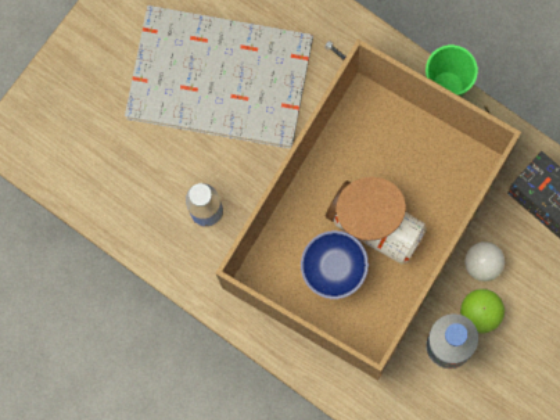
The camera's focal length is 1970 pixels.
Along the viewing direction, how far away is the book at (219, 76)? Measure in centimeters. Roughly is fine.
286 centimeters
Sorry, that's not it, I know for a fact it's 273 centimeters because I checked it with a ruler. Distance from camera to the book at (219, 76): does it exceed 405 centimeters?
no
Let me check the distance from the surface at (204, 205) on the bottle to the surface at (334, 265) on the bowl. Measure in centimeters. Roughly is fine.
20 centimeters
